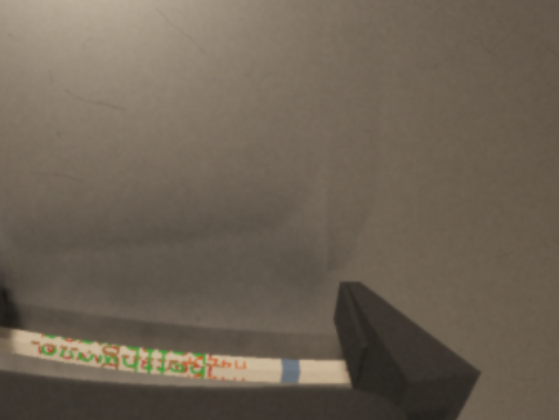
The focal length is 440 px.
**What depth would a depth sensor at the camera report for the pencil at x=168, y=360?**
~10.9 centimeters

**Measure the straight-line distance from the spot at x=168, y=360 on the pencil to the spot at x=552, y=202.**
~13.2 centimeters

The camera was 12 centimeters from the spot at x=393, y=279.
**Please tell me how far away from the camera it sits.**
12 centimeters

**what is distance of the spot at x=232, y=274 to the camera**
~11.1 centimeters

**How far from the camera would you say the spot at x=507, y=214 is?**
~12.5 centimeters

